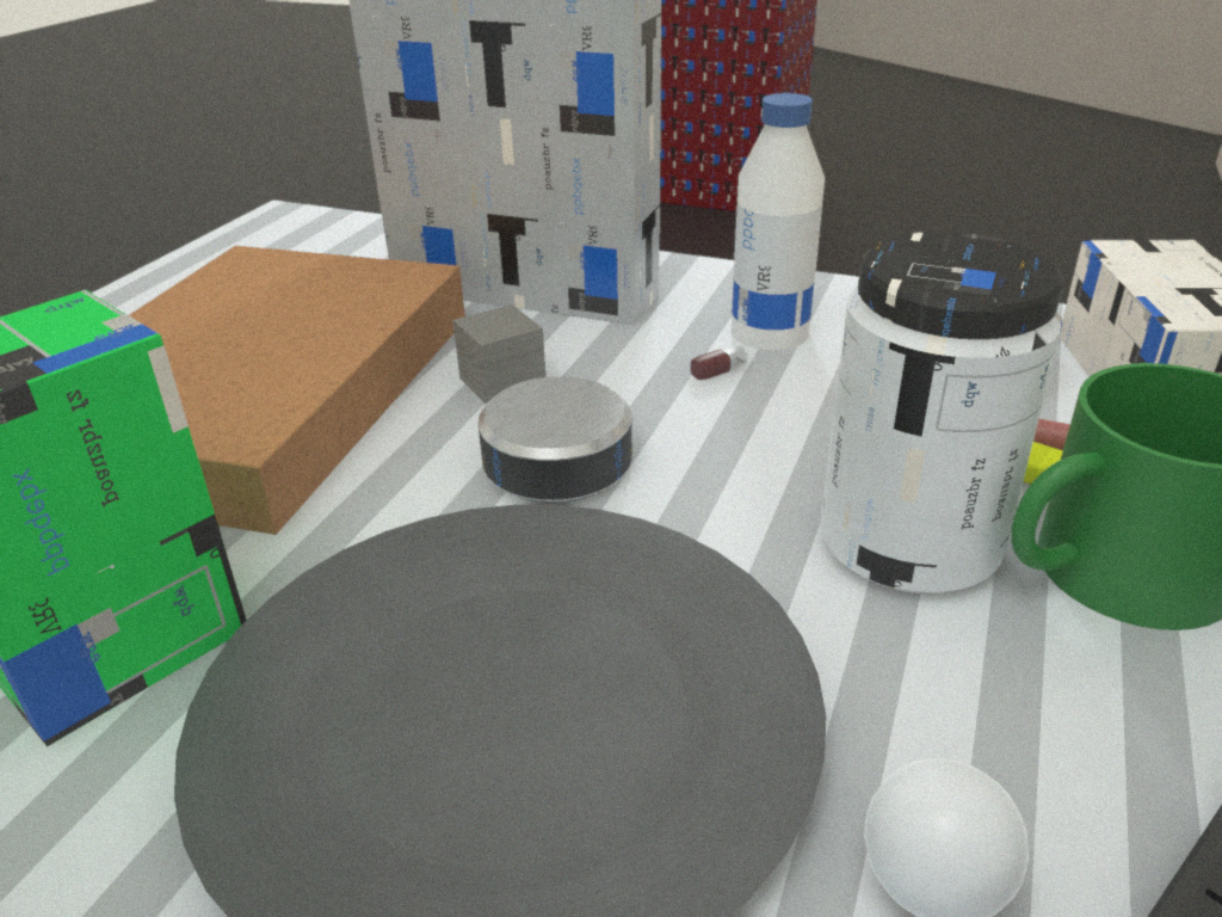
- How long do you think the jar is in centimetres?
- 16.4 cm.
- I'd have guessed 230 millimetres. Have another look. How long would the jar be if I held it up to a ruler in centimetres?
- 16.4 cm.
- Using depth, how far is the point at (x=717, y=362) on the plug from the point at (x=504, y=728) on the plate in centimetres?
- 31.3 cm.
